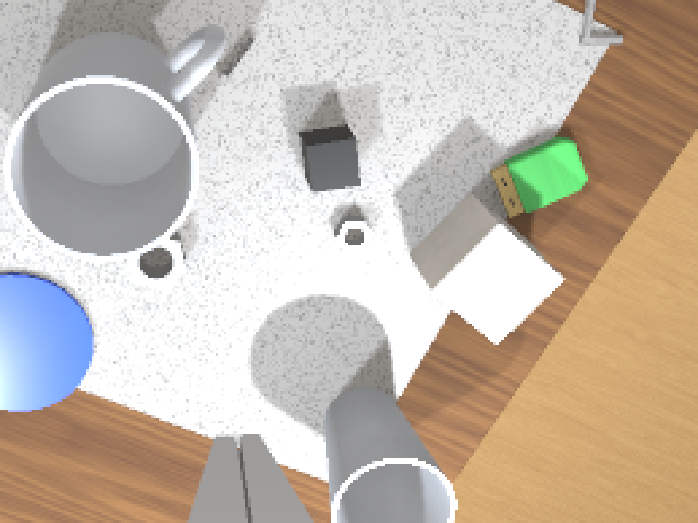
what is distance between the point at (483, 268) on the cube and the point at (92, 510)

302 millimeters

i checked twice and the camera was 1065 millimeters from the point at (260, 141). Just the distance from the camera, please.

1065 millimeters

